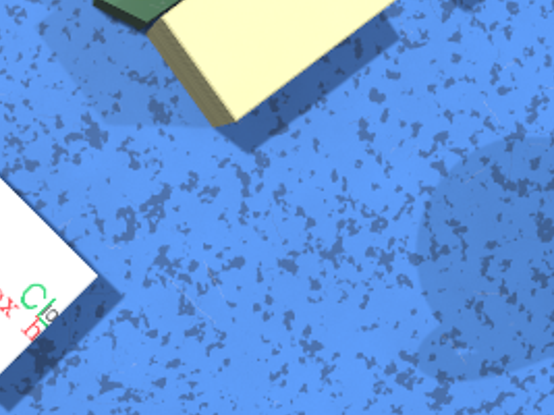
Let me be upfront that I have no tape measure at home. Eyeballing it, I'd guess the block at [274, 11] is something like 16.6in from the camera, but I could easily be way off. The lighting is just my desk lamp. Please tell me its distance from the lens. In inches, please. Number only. 12.9
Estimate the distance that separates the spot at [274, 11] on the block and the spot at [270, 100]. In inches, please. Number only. 1.8
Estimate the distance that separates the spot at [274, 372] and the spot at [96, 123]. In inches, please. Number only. 4.4
